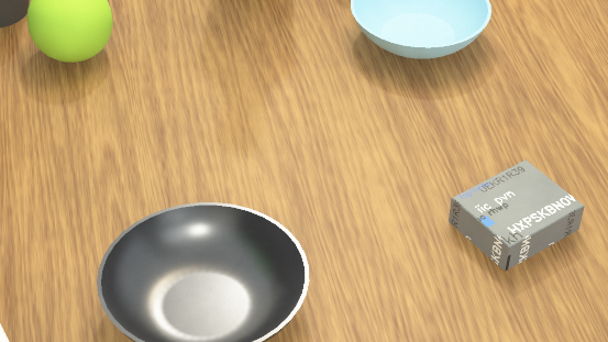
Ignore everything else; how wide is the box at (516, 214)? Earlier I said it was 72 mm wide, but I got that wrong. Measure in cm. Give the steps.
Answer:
Depth ≈ 94.2 cm
Endpoints: (469, 239), (560, 188)
Size in the image = √((560 - 469)² + (239 - 188)²) = 104 px
Focal length ≈ 1210 px
Actual size = depth × size in the image / focal length = 94.2 × 104 / 1210 = 8.1 cm
